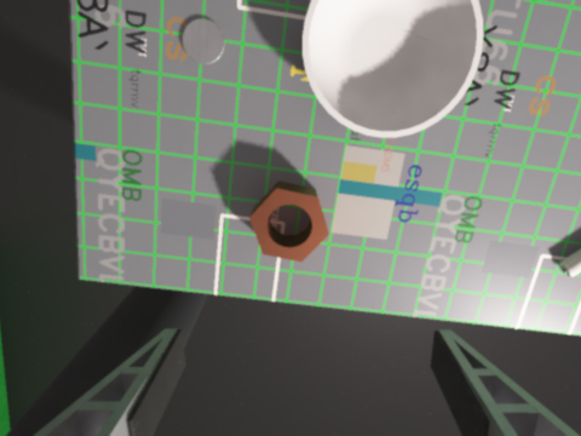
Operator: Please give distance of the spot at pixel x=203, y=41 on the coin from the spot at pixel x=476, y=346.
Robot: about 1459mm
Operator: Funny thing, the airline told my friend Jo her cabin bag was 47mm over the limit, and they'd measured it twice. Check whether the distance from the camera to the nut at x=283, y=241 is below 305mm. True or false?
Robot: true
